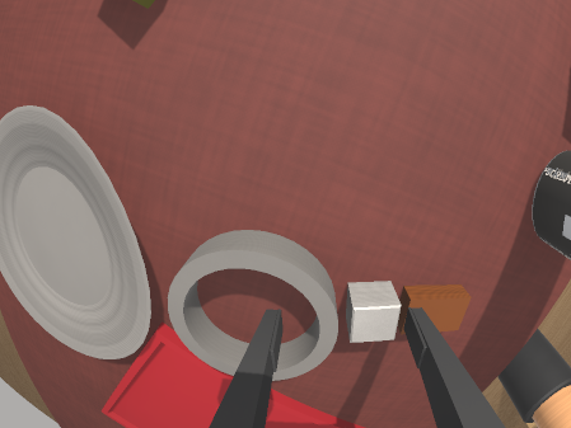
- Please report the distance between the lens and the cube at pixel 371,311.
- 135 millimeters or so.
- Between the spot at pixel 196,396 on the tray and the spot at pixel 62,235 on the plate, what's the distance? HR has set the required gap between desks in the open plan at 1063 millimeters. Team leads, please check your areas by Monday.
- Looks like 170 millimeters.
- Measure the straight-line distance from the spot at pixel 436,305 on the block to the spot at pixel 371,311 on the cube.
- It comes to 44 millimeters.
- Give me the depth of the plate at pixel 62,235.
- About 165 millimeters.
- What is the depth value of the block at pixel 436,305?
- Somewhere near 143 millimeters.
